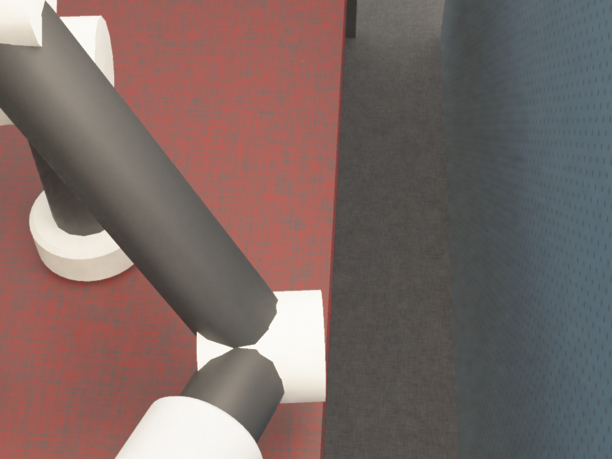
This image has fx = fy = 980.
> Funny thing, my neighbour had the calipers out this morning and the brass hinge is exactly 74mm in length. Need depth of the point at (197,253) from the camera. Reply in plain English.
The camera sees the point at (197,253) at a depth of 526mm.
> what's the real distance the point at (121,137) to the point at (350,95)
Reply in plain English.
Between the point at (121,137) and the point at (350,95), the distance is 1485mm.
